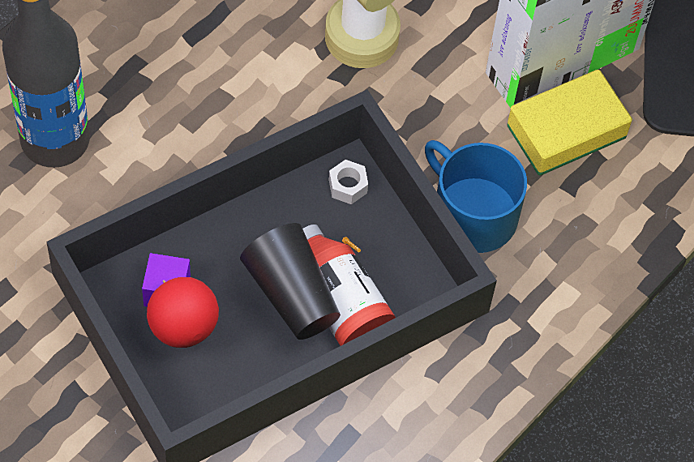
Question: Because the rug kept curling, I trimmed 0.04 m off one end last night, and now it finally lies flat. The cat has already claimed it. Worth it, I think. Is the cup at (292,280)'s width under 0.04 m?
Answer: No.

